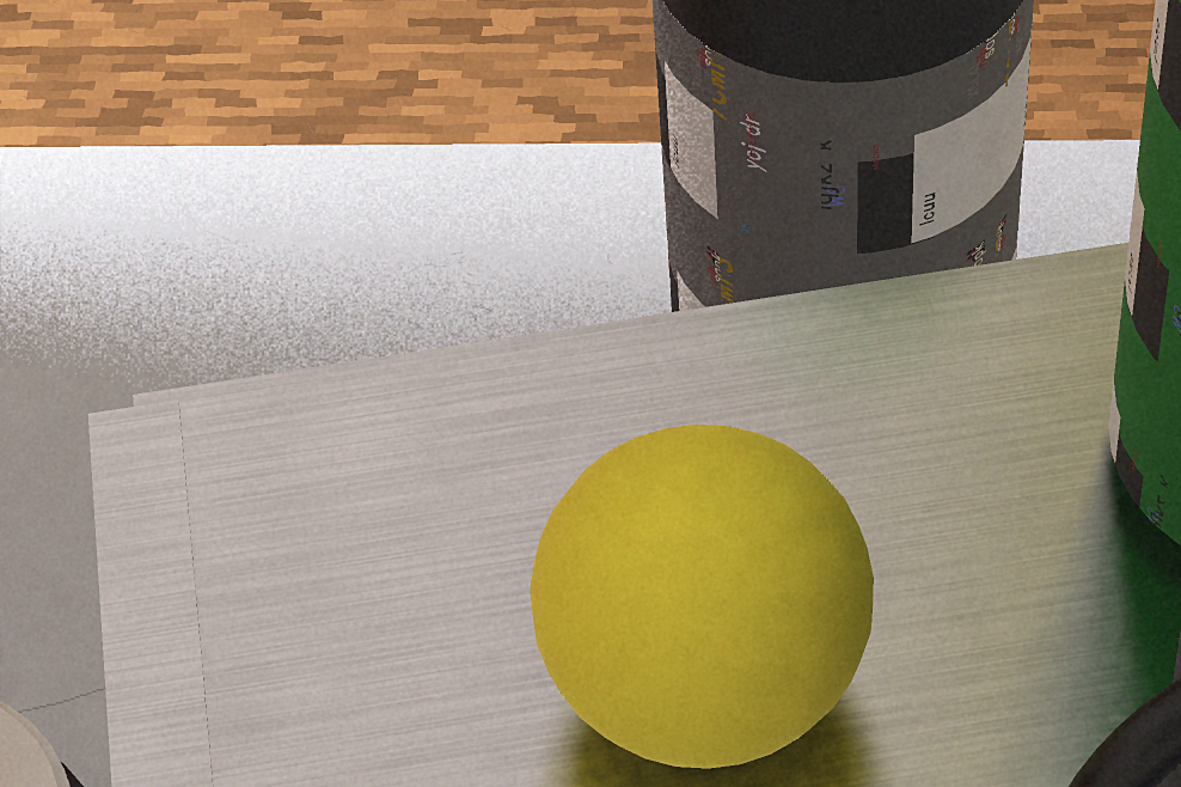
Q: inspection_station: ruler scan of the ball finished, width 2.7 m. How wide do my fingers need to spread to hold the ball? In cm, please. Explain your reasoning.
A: 2.7 m can't be right, so I'll go by the picture.
Distance ~ 48.3 cm
Edges: (534, 617), (872, 575)
Size in the image = sqrt((872 - 534)**2 + (617 - 575)**2) = 341 px
Focal length ~ 2980 px
Real size = distance * size in the image / focal length = 48.3 * 341 / 2980 = 5.5 cm
